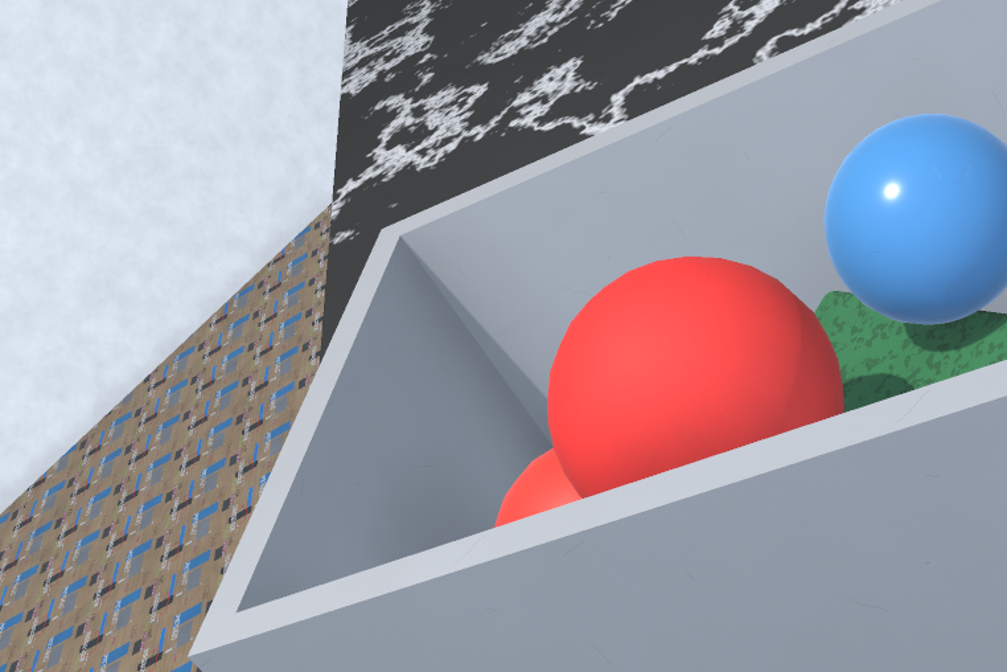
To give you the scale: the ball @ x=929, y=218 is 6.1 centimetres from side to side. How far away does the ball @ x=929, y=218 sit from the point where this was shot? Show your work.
Physical size = 6.1 cm, as given
Opposite edges: (854, 294), (1004, 143)
Apparent size = √((1004 − 854)² + (294 − 143)²) = 213 px
Focal length ≈ 1480 px
Depth = focal length × physical size ÷ apparent size = 1480 × 6.1 ÷ 213 = 42.4 cm
